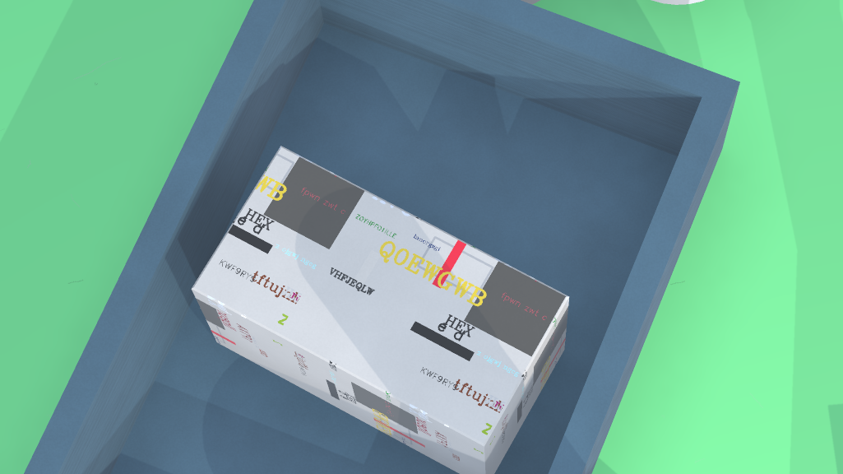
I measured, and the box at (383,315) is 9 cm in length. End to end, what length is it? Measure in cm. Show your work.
Physical span ≈ 9.0 cm (from the question)
Answer: 9.0 cm
